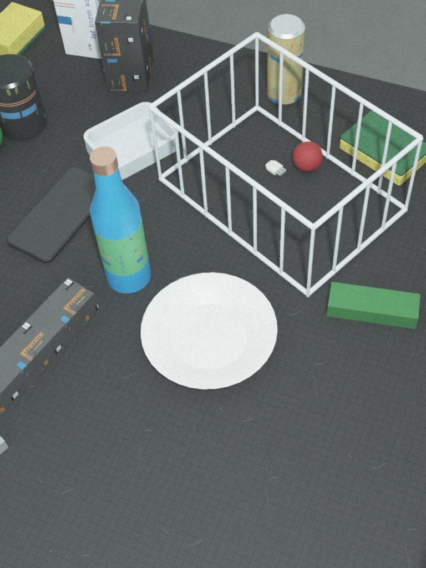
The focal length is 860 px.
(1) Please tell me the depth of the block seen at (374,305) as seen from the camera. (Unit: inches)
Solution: The block seen at (374,305) sits about 42.9in away.
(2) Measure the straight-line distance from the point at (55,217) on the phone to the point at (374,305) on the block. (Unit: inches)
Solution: approx 18in
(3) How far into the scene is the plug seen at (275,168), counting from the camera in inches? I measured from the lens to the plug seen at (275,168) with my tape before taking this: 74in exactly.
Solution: From what you told me, 74in.
